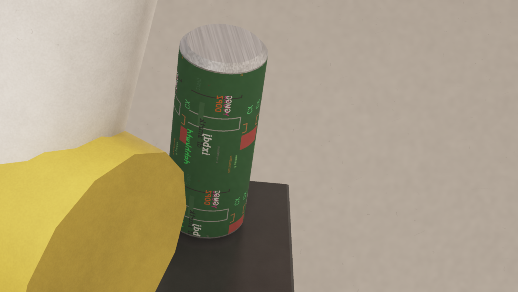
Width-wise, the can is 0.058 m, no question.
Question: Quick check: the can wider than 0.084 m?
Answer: No.

